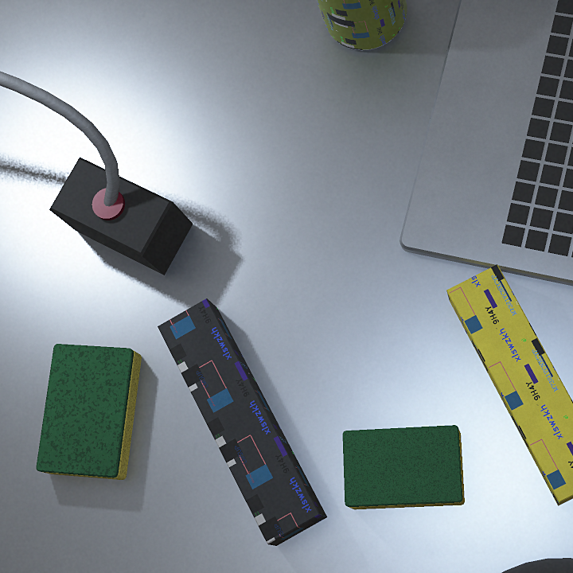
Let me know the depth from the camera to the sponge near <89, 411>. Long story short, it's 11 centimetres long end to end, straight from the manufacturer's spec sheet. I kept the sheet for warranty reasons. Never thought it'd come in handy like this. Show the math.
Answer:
Real size ≈ 11.0 cm, as given
Edge pixels: (80, 476), (97, 346)
Size in pixels = √((97 - 80)² + (476 - 346)²) = 131 px
Focal length ≈ 1200 px
Distance = focal length · real size / size in pixels = 1200 · 11.0 / 131 = 100.8 cm
